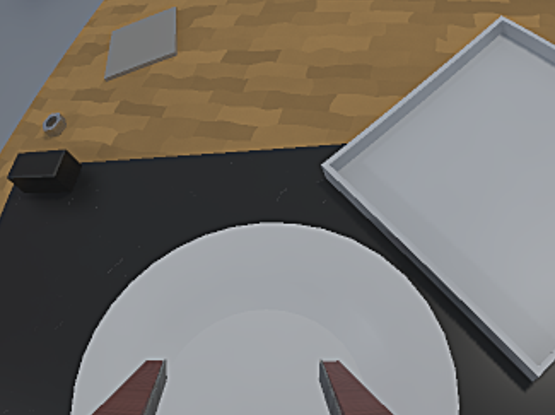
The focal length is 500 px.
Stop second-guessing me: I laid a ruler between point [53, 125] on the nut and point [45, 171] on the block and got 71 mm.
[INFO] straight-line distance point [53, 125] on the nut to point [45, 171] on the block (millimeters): 71
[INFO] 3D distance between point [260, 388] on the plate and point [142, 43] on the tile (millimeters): 326
